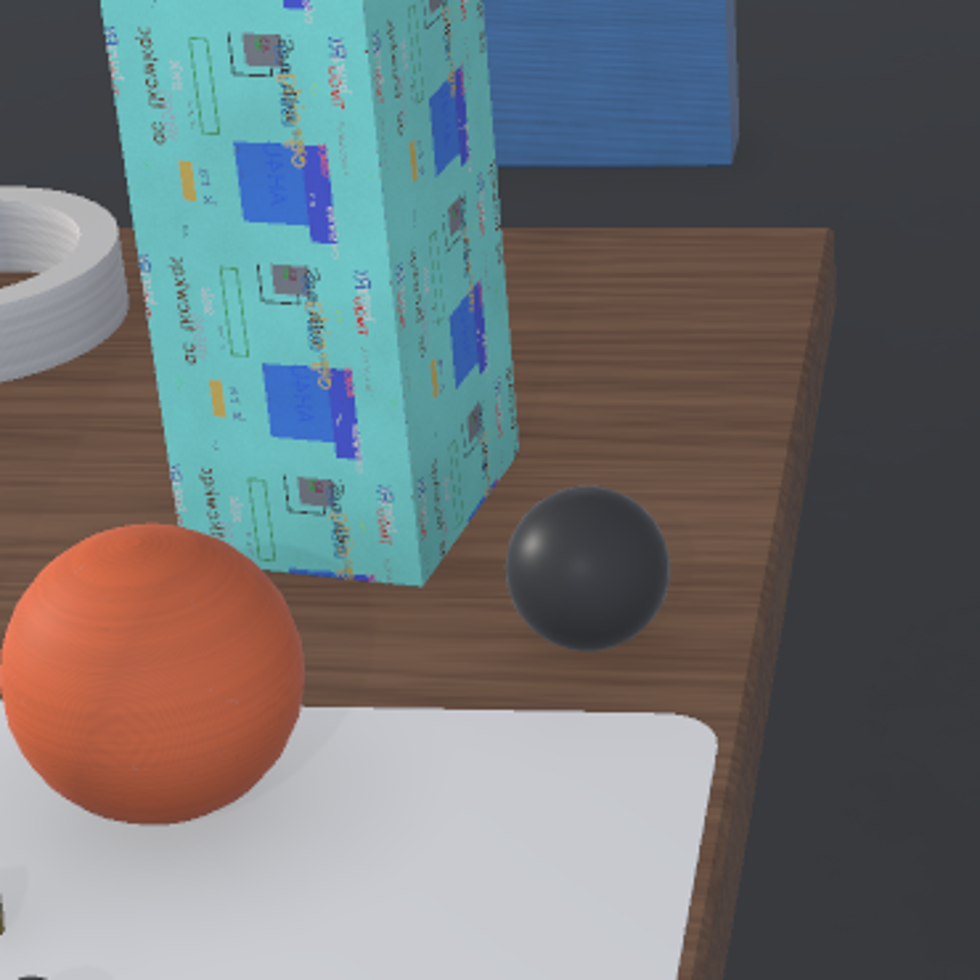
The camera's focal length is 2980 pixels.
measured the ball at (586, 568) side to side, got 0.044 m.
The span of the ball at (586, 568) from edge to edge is 0.044 m.
